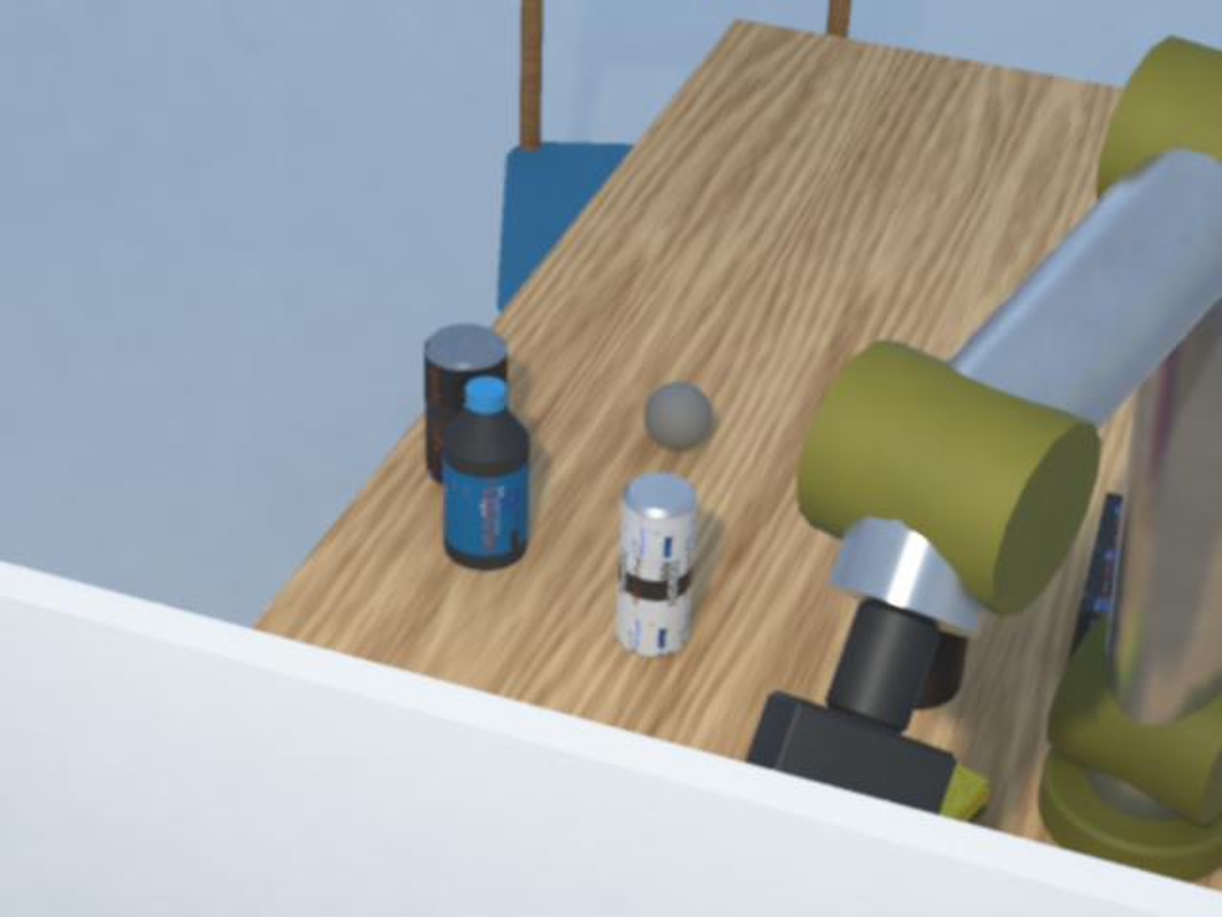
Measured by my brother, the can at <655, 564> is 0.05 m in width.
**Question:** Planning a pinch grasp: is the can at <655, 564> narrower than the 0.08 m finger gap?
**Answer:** yes

